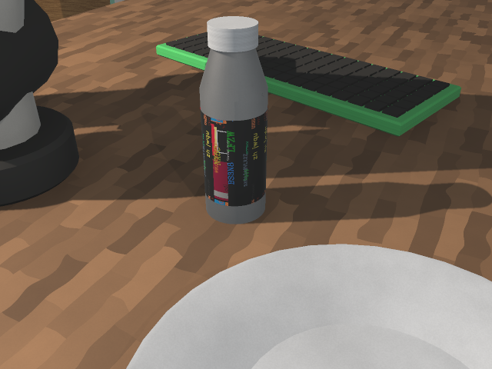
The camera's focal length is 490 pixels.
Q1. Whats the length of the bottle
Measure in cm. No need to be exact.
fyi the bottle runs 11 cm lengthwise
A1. 11

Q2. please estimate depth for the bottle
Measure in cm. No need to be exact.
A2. 24

